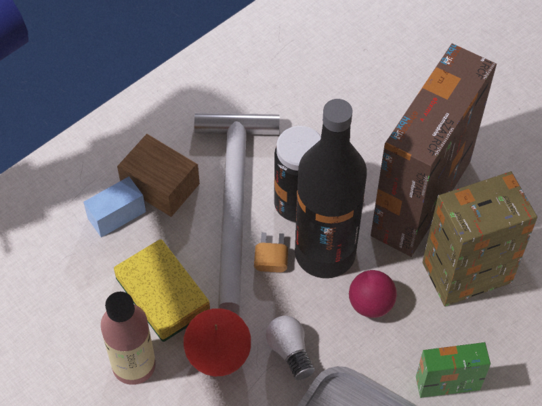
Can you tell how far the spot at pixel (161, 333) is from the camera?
140.3 cm
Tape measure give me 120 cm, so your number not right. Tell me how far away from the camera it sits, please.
120 cm
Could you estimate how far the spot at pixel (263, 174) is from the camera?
132 cm
